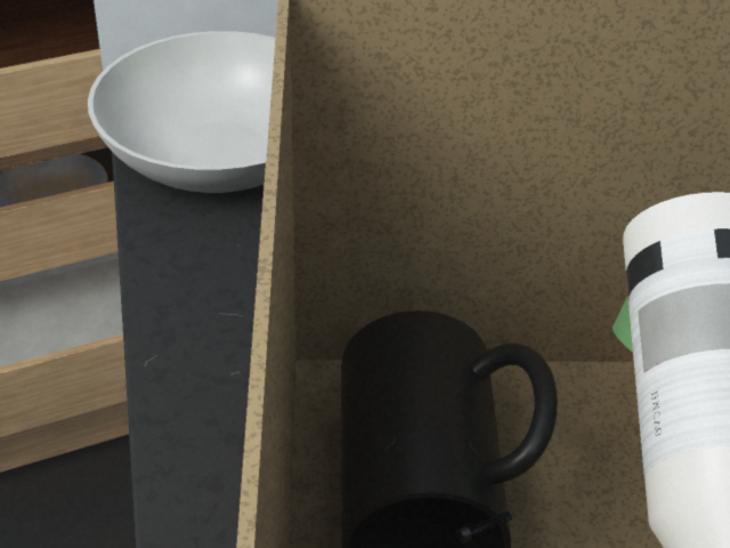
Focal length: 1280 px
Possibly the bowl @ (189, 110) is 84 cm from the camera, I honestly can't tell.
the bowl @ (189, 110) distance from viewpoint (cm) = 85
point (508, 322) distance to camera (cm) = 66
